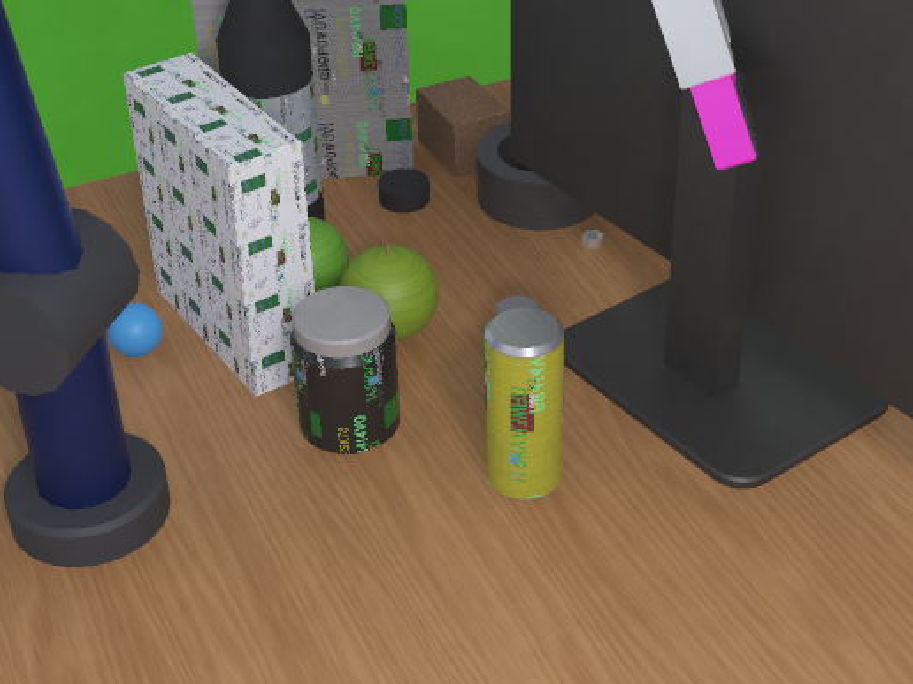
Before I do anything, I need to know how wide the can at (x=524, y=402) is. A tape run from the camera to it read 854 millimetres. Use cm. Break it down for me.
Distance = 85.4 cm (as stated)
Edges: (485, 403), (561, 403)
Size in pixels = 561 - 485 = 76 px
Focal length ≈ 1580 px
Physical size = distance × size in pixels / focal length = 85.4 × 76 / 1580 = 4.1 cm
